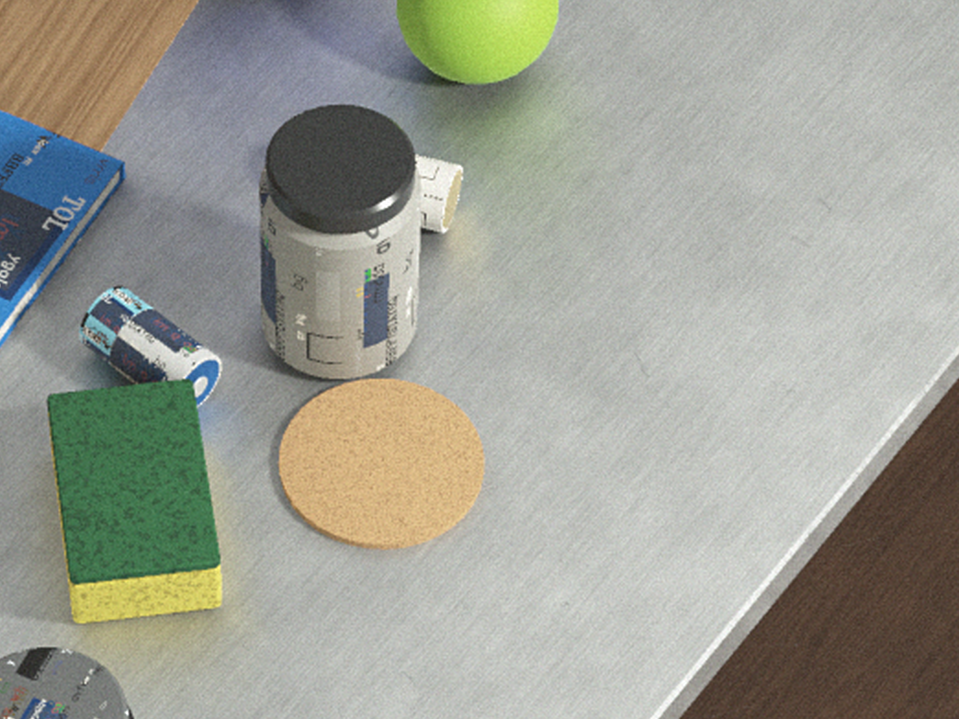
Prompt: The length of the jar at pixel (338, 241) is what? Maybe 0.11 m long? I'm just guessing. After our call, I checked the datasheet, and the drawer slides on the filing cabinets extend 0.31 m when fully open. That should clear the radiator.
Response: 0.13 m

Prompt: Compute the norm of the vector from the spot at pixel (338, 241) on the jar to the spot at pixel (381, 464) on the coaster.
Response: 0.11 m

